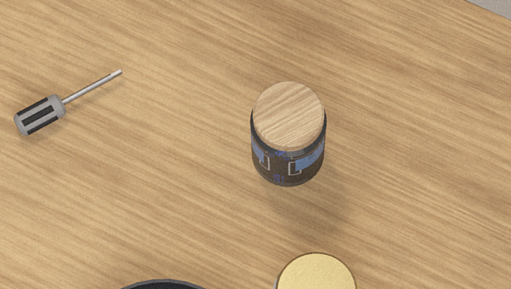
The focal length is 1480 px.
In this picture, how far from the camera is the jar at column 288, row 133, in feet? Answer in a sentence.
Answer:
The distance between the lens and the jar at column 288, row 133 is 4 ft.
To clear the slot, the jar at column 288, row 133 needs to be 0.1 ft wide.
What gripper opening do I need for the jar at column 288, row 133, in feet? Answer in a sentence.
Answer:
The jar at column 288, row 133 has a width of 0.2 ft.
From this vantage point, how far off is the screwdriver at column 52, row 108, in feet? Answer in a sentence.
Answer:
Relative to the camera, the screwdriver at column 52, row 108 sits at a depth of 4.3 ft.
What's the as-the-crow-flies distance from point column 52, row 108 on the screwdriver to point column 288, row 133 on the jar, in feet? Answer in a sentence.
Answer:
Measured in 3D, the distance from point column 52, row 108 on the screwdriver to point column 288, row 133 on the jar is 0.8 ft.
